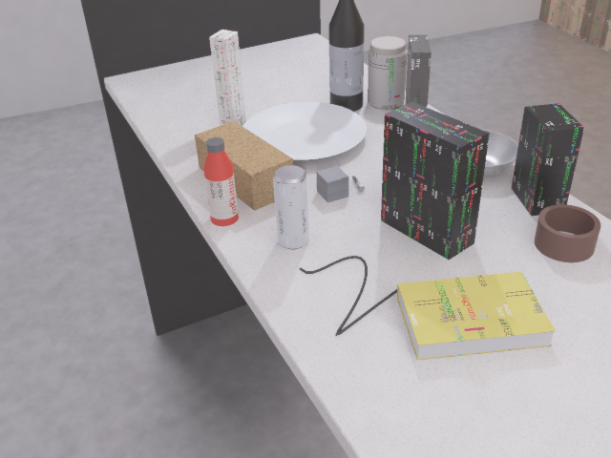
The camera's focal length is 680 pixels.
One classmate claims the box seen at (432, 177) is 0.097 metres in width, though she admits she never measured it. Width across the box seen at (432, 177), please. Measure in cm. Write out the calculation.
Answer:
Depth ≈ 108.4 cm
Edges: (383, 174), (482, 187)
Size in the image = √((482 - 383)² + (187 - 174)²) = 100 px
True size = depth × size in the image / focal length = 108.4 × 100 / 680 = 15.9 cm
